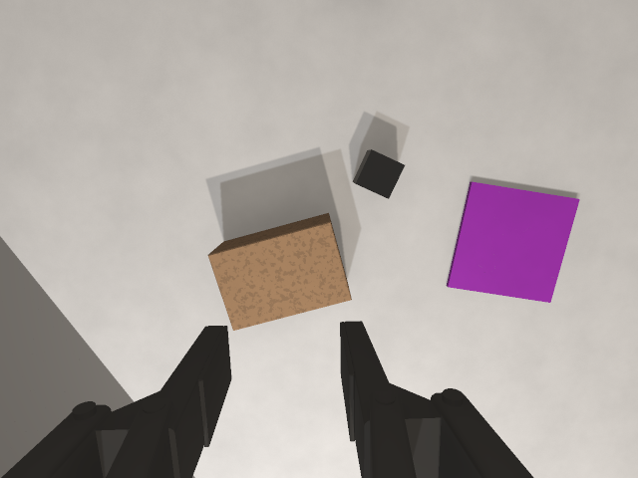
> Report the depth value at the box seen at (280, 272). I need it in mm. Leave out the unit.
324
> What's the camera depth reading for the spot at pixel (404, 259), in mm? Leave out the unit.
380
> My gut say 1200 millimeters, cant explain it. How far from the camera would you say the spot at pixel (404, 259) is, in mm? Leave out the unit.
380
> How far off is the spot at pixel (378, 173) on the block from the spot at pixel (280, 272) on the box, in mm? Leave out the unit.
115
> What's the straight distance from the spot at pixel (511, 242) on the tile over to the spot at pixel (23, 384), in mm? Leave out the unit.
1352
